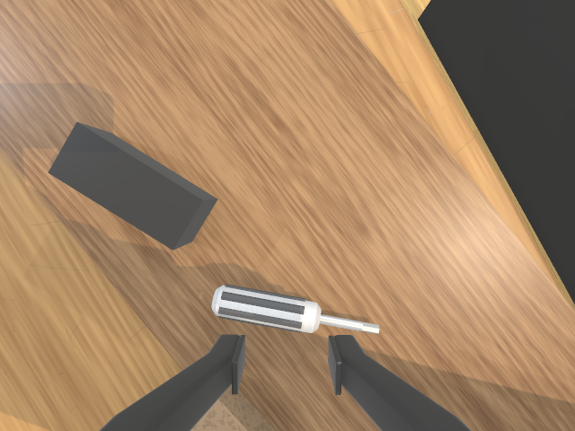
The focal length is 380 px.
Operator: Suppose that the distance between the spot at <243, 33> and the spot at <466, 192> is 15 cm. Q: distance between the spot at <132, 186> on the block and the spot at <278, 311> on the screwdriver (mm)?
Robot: I get 96 millimeters.
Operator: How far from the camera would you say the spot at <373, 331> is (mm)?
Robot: 203 millimeters from the camera.
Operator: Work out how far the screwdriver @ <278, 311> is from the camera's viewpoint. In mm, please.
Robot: It's 198 millimeters away.
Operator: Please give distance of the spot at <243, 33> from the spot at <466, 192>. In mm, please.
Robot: From what you told me, 150 millimeters.
